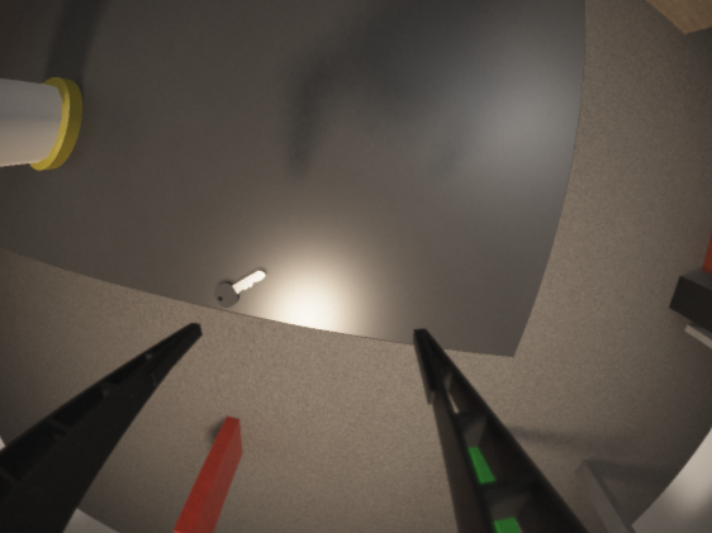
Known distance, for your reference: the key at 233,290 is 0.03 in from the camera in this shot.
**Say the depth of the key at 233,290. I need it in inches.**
I think there's been a mix-up: it looks like 8.9 in, not 0.03 in.

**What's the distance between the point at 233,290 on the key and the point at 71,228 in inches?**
around 7.5 in

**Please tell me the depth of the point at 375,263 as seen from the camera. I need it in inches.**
around 8.8 in

